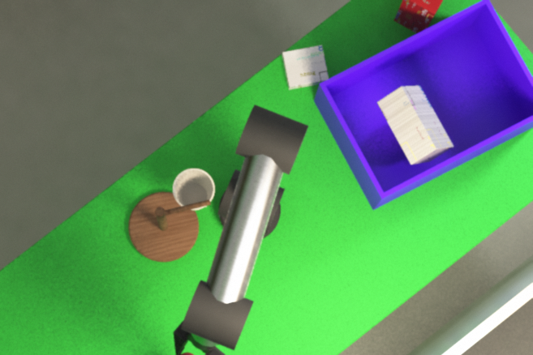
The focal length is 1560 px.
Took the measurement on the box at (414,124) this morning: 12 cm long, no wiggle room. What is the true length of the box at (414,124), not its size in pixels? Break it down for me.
True size ≈ 12.0 cm (as stated)
So the length is 12.0 cm.
